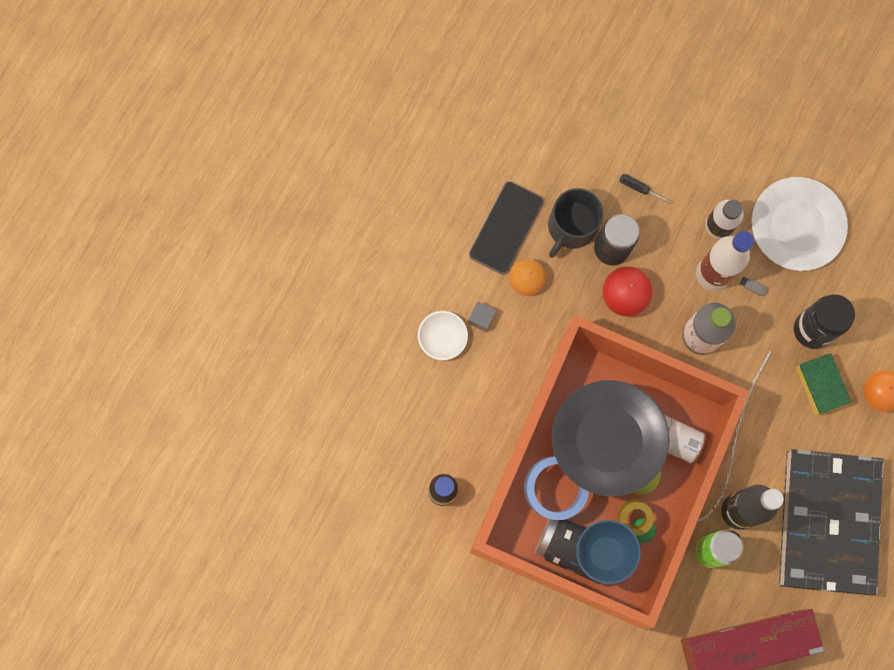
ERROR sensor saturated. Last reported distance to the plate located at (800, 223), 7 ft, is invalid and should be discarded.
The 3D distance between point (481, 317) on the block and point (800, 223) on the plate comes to 1.9 ft.
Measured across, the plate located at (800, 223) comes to 0.5 ft.
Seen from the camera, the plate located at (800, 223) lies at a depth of 9 ft.
